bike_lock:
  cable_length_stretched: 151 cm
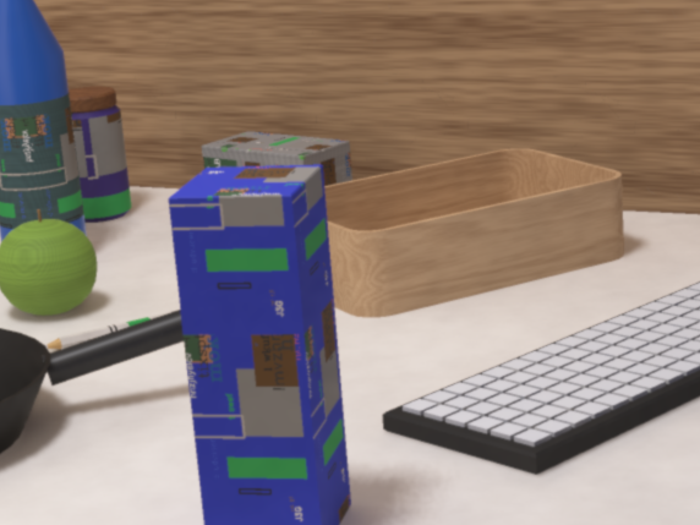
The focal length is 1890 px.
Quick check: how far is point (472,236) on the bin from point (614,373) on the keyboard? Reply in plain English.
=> That's roughly 27 cm.
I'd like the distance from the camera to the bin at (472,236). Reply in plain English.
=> It's roughly 148 cm from the lens.
